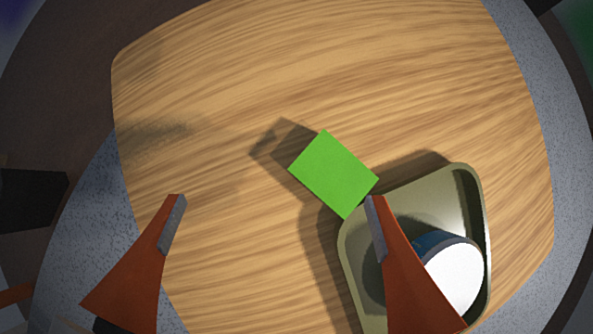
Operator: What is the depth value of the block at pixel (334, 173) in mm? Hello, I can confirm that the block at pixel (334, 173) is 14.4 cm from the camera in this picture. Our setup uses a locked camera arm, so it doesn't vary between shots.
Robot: 144 millimetres
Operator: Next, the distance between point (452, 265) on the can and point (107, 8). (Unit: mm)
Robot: 2272 millimetres
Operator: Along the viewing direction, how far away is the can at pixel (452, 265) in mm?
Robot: 122 millimetres
